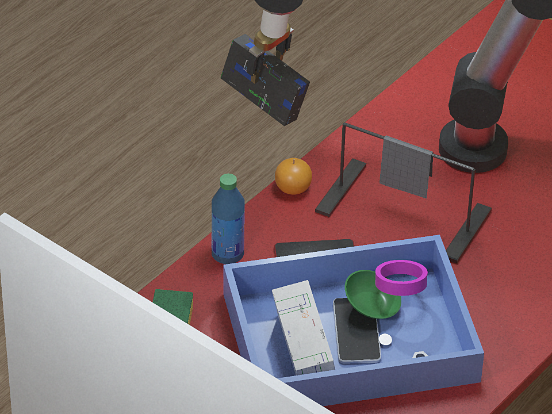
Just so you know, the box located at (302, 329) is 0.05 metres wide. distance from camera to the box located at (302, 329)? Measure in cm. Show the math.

Real size = 5.0 cm (from the question)
Edges: (284, 335), (321, 324)
Apparent size = sqrt((321 - 284)**2 + (335 - 324)**2) = 39 px
Focal length ~ 2480 px
Depth = focal length * real size / apparent size = 2480 * 5.0 / 39 = 317.9 cm
